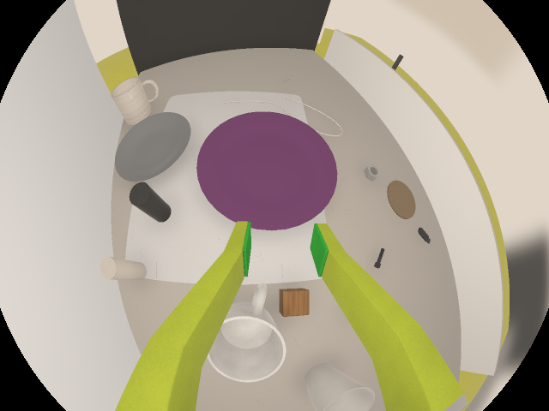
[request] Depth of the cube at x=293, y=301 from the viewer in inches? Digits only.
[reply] 9
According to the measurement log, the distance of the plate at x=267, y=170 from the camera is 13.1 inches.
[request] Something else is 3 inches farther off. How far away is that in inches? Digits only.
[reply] 16.1
